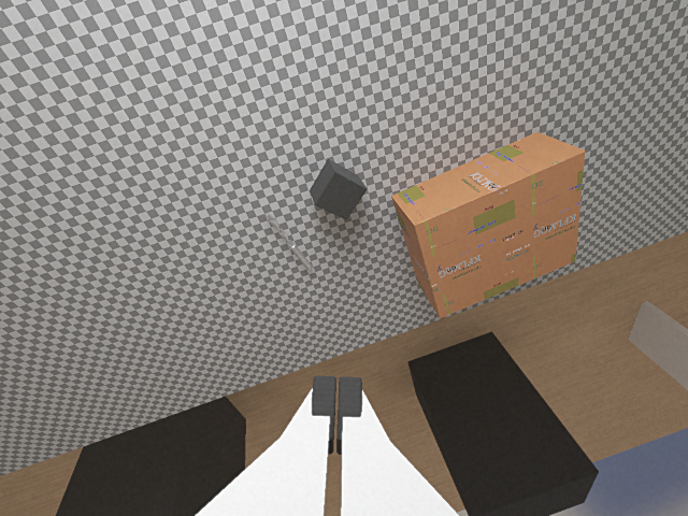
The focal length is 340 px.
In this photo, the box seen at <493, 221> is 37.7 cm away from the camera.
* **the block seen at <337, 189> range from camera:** 35.3 cm
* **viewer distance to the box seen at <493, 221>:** 37.7 cm
